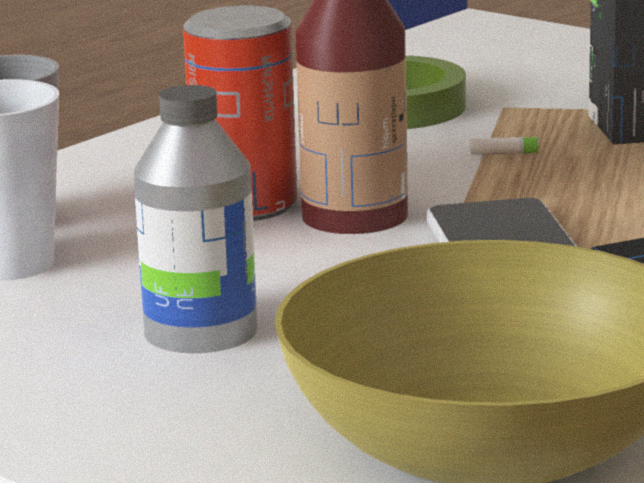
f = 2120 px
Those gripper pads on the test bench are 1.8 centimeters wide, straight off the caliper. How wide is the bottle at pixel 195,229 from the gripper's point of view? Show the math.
Distance from the camera ≈ 111.9 cm
Opposite edges: (137, 222), (252, 215)
Size in the image = √((252 − 137)² + (222 − 215)²) = 115 px
True size = distance from the camera × size in the image ÷ focal length = 111.9 × 115 ÷ 2120 = 6.1 cm
